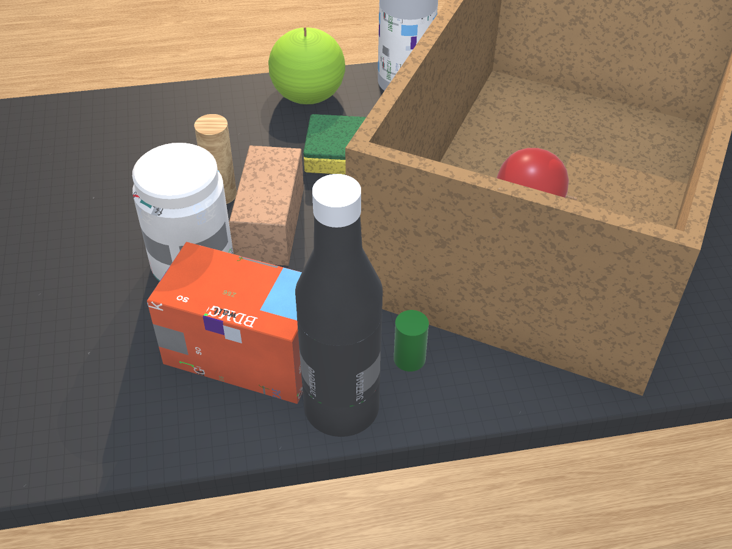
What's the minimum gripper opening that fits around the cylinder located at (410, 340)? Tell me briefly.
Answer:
Somewhere near 2.5 cm.
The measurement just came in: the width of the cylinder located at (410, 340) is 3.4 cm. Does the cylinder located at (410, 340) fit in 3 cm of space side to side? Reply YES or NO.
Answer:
NO
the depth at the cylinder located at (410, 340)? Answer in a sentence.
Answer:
The depth is 98.9 cm.
